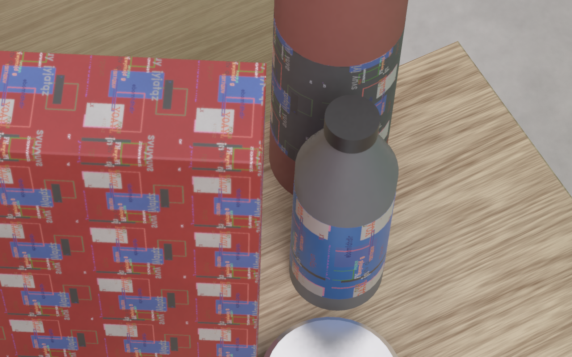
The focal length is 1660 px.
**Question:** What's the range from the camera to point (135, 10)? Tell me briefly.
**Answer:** 1.368 metres, roughly.

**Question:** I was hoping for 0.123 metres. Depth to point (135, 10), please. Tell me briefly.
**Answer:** Approximately 1.368 metres.

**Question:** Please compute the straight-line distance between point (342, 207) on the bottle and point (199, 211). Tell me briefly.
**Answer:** Approximately 0.156 metres.

